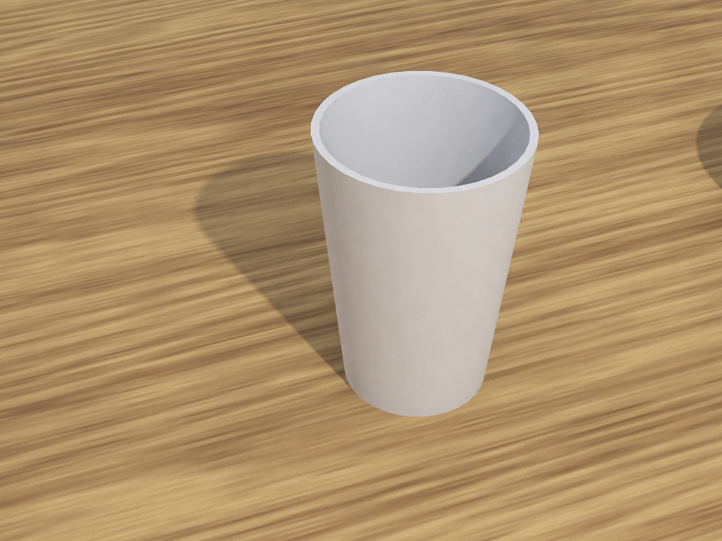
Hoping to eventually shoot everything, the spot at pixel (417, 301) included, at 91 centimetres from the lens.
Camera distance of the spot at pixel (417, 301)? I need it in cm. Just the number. 50.5
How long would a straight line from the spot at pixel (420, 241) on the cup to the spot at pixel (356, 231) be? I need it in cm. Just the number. 2.4
